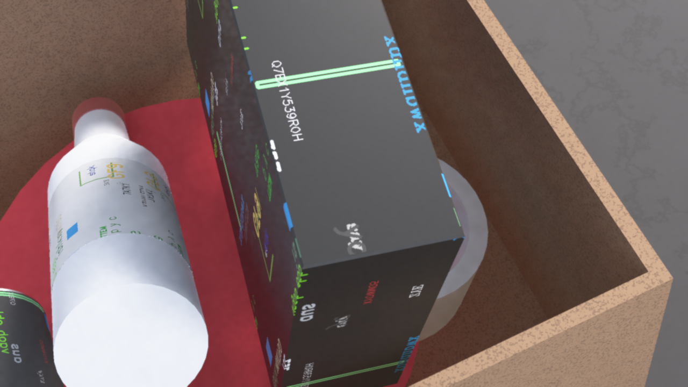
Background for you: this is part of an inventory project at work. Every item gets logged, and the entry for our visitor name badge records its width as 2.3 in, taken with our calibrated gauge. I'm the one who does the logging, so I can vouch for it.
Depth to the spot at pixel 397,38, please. 28.5 in.
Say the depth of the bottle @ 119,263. 16.6 in.
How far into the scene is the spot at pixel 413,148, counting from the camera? 14.9 in.
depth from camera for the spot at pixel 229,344 23.4 in.
